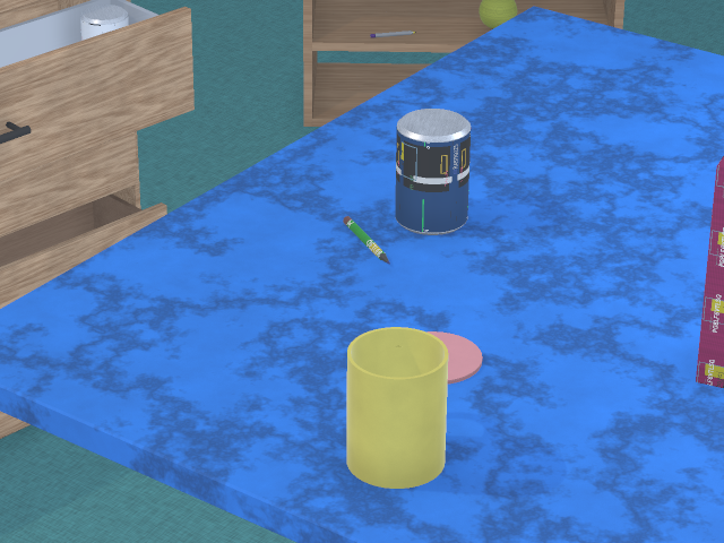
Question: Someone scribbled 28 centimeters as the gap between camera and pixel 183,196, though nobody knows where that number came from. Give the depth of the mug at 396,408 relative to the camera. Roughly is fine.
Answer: 172 centimeters

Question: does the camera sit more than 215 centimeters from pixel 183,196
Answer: yes

